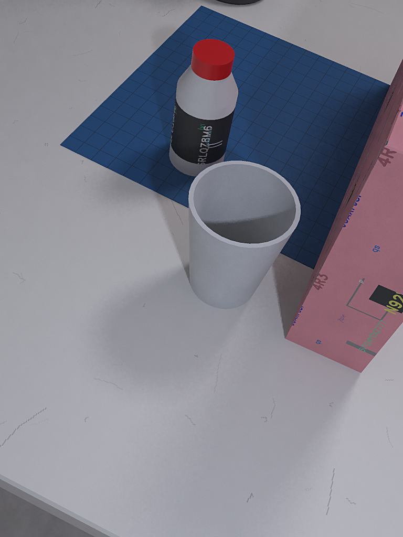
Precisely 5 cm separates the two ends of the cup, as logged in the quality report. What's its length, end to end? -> 5 cm
